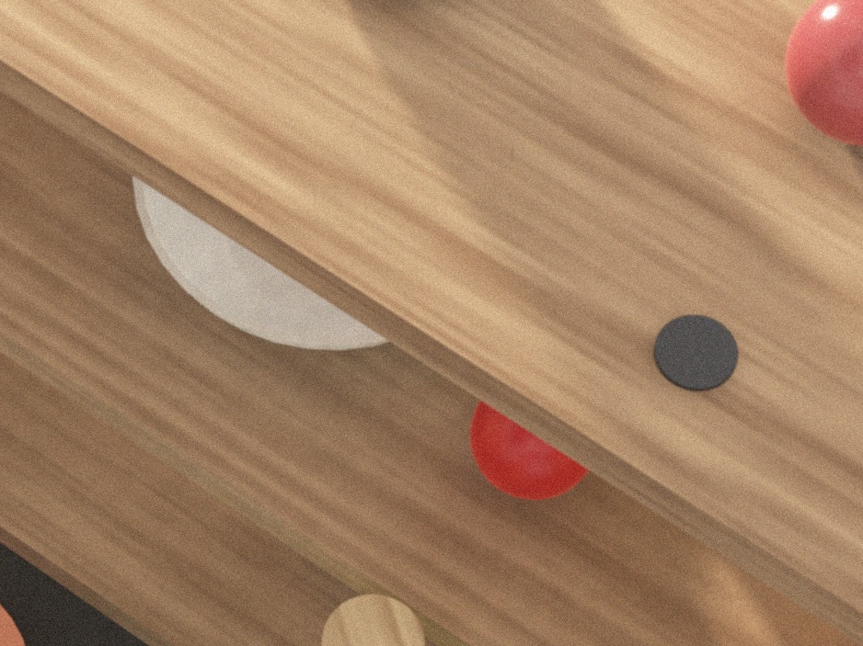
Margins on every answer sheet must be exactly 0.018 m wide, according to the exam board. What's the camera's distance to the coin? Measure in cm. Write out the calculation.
Actual size ≈ 2.1 cm
Edge pixels: (654, 352), (737, 352)
Apparent size = 737 − 654 = 83 px
Focal length ≈ 3060 px
Distance from the camera = focal length × actual size / apparent size = 3060 × 2.1 / 83 = 77.4 cm
